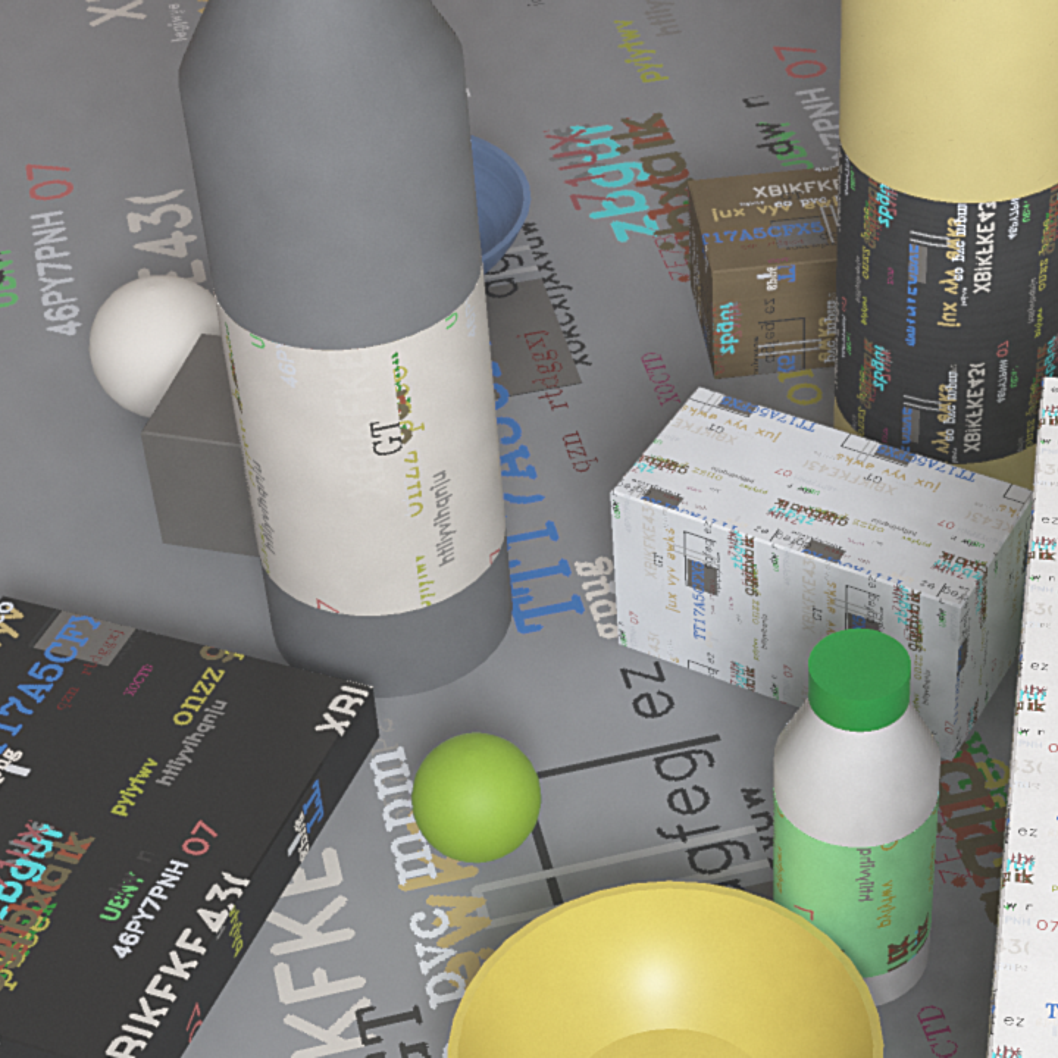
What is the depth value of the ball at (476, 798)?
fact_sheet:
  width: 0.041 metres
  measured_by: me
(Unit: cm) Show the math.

Real size = 4.1 cm (given)
Edge pixels: (412, 797), (540, 797)
Size in the image = 540 - 412 = 128 px
Focal length ~ 2670 px
Distance = focal length * real size / size in the image = 2670 * 4.1 / 128 = 85.5 cm
